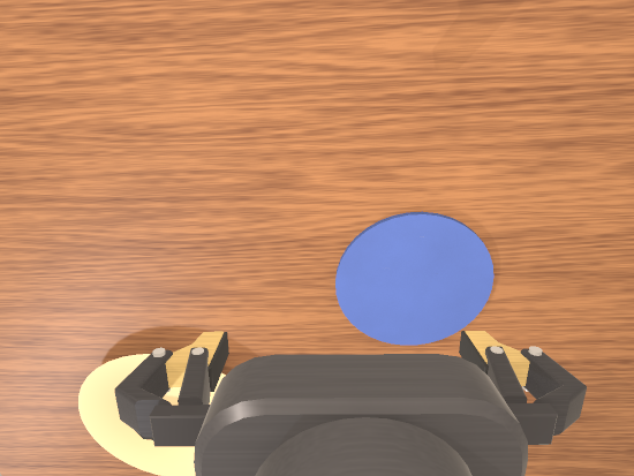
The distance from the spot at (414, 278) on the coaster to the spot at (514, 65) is 0.131 meters.
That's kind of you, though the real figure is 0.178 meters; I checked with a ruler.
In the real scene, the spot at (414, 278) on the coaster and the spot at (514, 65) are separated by 0.178 meters, point to point.
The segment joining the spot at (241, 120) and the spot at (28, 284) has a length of 0.267 meters.
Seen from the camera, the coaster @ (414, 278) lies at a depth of 0.353 meters.
